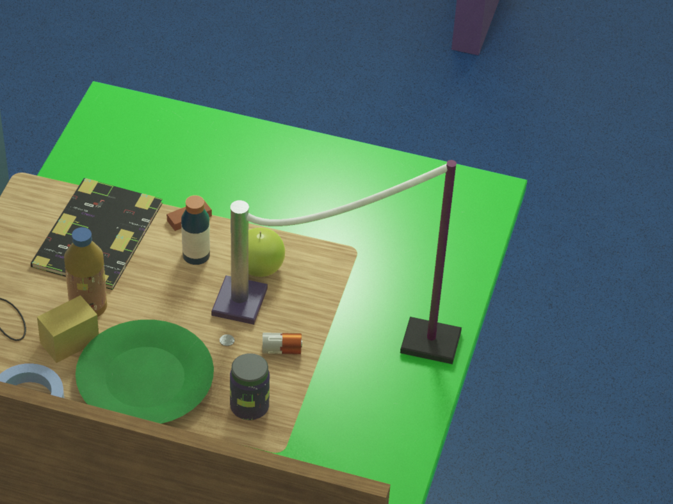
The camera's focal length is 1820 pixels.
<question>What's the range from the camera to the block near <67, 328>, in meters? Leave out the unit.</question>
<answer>2.79</answer>
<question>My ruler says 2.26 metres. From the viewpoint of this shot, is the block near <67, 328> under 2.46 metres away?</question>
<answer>Yes.</answer>
